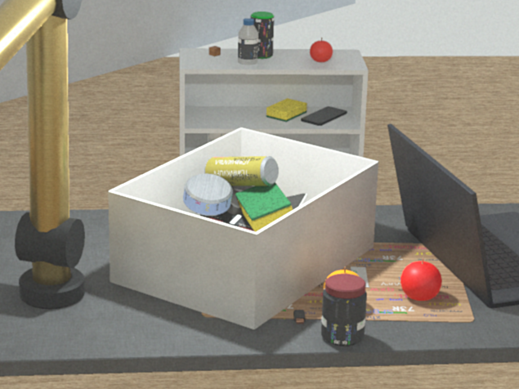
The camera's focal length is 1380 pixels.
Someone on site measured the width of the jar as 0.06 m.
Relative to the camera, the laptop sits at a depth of 2.07 m.
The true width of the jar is 0.06 m.
